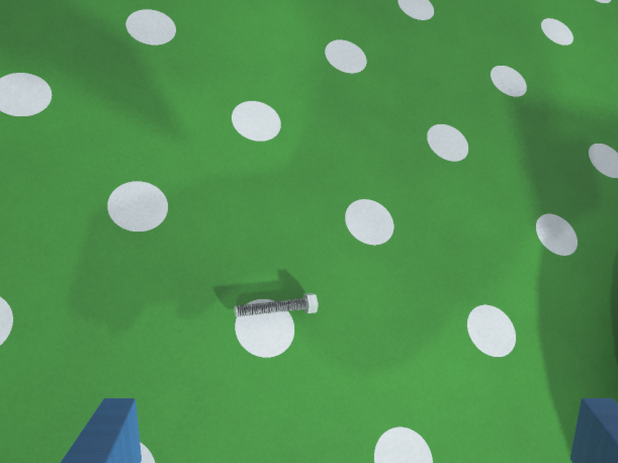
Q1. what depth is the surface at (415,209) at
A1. 174 mm

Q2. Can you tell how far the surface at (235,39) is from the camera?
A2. 187 mm

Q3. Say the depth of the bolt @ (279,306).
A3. 144 mm

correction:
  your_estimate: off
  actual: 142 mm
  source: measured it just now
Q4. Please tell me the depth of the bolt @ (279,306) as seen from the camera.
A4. 142 mm

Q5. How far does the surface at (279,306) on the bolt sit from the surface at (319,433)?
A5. 31 mm

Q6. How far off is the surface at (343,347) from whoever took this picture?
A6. 145 mm

